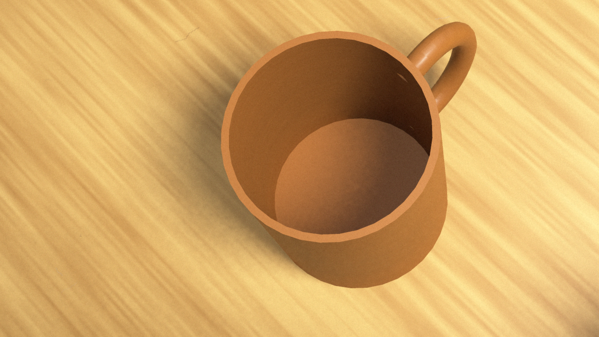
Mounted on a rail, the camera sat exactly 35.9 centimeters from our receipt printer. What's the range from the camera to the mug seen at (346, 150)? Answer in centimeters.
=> 50.7 centimetres
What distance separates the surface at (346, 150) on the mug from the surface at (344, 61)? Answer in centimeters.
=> 7.6 centimetres
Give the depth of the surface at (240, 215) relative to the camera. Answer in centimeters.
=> 51.1 centimetres
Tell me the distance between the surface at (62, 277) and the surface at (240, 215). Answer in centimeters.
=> 8.9 centimetres
